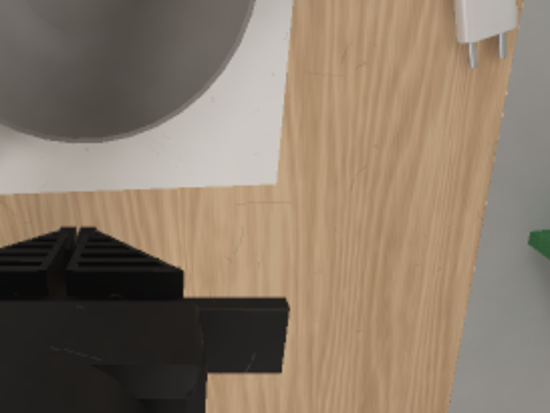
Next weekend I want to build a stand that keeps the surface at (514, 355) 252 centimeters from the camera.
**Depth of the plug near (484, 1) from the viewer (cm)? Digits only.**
35

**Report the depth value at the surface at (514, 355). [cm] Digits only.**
194

